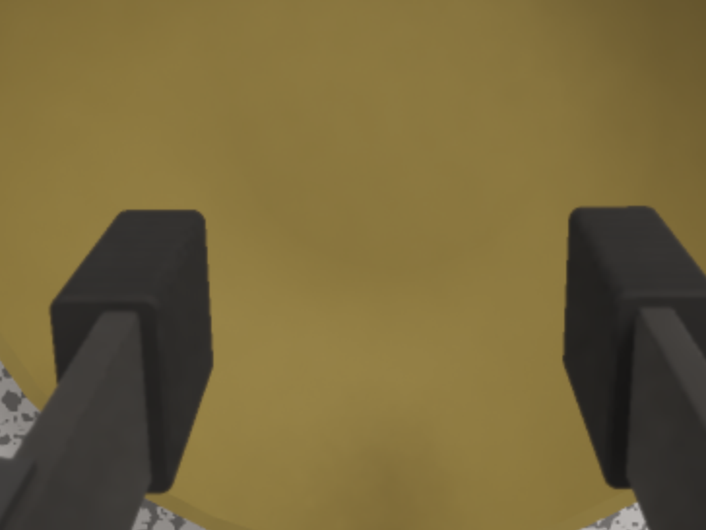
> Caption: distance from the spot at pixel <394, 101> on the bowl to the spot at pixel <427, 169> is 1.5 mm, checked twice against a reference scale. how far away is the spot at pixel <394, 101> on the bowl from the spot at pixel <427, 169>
It looks closer to 1.5 centimeters, so I'd double-check that 1.5 mm.
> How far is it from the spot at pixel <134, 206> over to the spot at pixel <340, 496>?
around 6.6 centimeters
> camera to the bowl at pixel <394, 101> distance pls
around 21.6 centimeters
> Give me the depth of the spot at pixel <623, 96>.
around 21.3 centimeters
